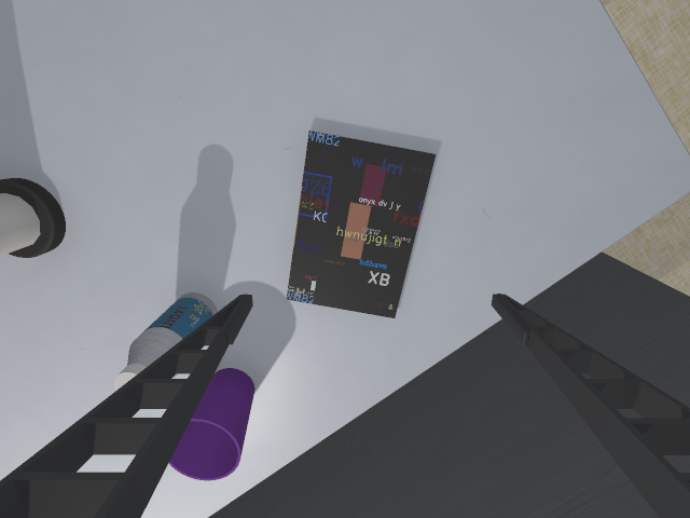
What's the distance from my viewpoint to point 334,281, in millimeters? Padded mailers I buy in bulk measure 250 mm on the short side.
Estimated at 432 mm.

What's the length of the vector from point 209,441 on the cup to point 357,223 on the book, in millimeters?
I'd say 323 mm.

